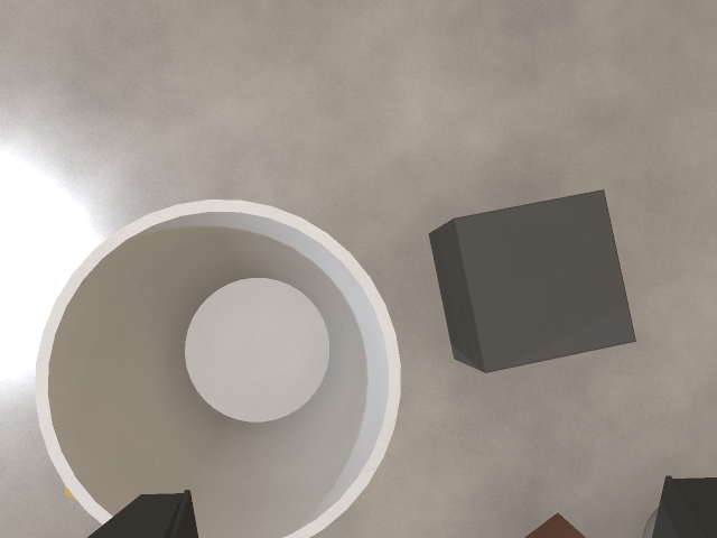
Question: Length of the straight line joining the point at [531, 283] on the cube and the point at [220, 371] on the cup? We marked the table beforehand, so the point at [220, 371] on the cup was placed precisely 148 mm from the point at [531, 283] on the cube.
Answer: 148 mm.

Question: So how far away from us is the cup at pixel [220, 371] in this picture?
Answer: About 306 mm.

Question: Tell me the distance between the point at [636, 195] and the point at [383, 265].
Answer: About 132 mm.

